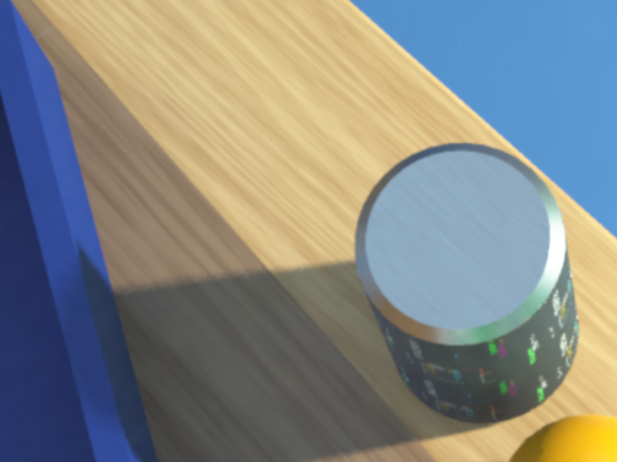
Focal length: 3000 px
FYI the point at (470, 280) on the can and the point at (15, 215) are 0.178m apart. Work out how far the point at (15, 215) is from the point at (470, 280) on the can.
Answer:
0.178m
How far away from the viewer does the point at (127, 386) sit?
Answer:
0.847m
